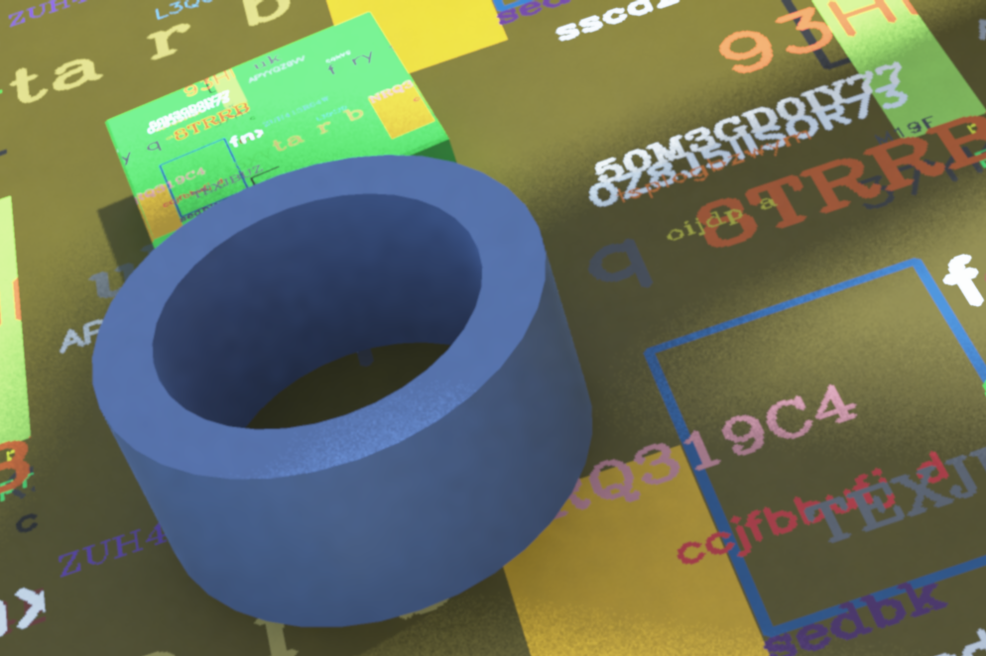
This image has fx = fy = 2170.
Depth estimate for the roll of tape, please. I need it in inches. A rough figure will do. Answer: I'd say 17 inches.
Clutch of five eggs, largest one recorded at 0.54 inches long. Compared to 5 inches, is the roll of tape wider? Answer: nope
